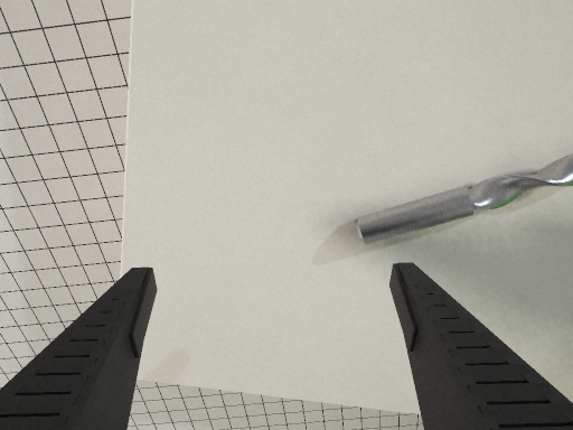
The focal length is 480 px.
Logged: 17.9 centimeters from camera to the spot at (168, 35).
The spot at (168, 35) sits 17.9 centimeters from the camera.
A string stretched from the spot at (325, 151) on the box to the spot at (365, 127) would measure 2 centimeters.
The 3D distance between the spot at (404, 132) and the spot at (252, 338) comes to 14.3 centimeters.
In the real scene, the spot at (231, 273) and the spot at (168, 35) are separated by 11.8 centimeters, point to point.
